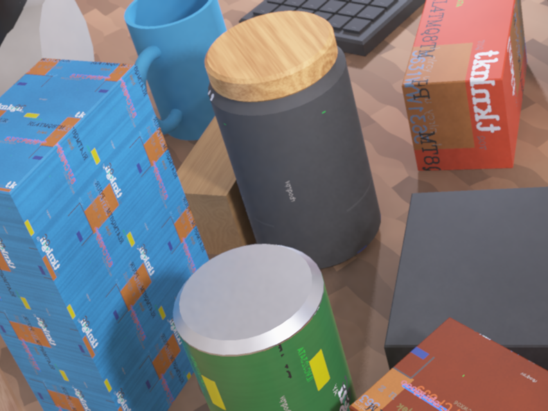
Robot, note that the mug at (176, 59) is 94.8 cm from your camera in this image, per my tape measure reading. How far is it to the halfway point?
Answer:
It works out to 47.4 cm.
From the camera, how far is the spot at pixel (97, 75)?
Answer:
That's 65.6 cm.
